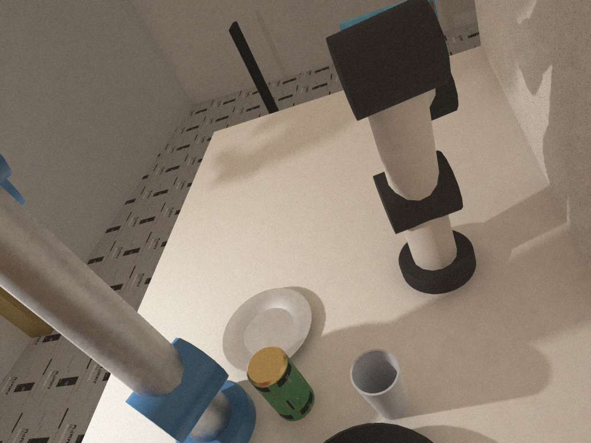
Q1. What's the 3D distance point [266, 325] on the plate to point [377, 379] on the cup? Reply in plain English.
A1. Straight-line distance, point [266, 325] on the plate to point [377, 379] on the cup: 0.272 m.

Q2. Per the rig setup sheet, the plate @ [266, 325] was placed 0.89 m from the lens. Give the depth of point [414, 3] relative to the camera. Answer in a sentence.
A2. The z-distance from the camera to point [414, 3] is 0.48 m.

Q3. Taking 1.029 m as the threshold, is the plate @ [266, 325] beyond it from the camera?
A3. No.

